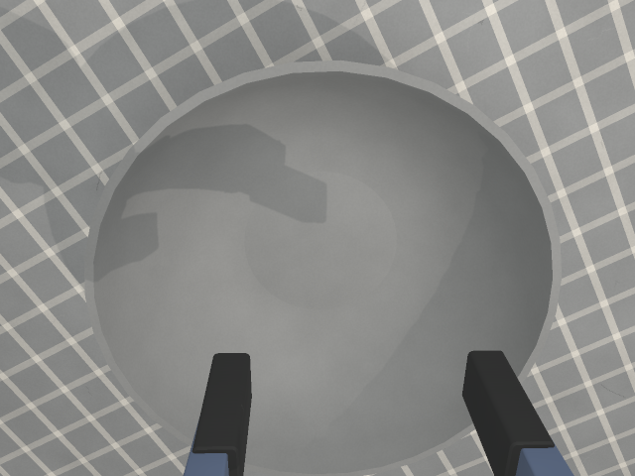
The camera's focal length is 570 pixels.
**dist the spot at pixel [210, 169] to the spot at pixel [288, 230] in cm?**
4.2

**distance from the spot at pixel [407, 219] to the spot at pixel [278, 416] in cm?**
9.9

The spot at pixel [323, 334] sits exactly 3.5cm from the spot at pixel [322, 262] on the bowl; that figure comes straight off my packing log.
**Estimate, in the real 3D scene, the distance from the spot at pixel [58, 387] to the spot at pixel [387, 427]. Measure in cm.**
15.5

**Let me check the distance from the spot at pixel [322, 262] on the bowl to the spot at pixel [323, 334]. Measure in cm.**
3.5

